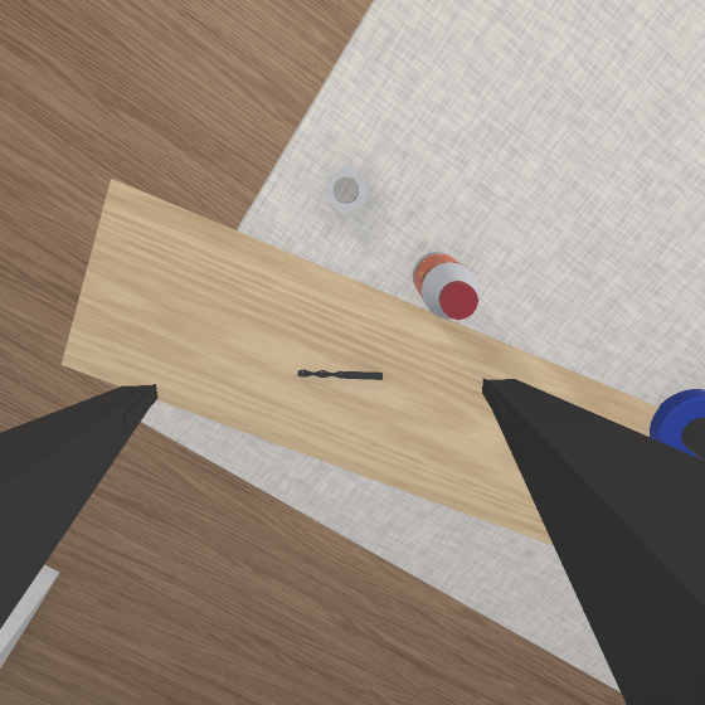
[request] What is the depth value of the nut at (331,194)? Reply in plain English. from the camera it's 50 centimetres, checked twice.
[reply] The camera is 50 centimetres from the nut at (331,194).
